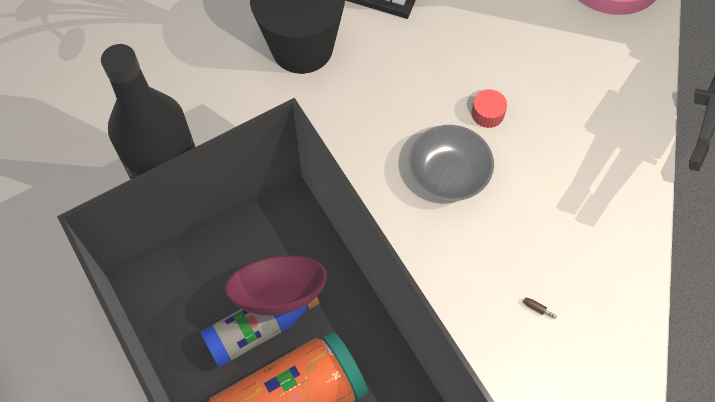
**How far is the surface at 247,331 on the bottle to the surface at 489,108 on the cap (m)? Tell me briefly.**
approx 0.39 m

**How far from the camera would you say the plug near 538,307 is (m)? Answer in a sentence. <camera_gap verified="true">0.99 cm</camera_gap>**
That 0.99 cm doesn't fit this picture. I'd estimate 0.99 m.

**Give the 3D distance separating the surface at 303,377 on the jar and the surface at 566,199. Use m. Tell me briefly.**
Around 0.39 m.

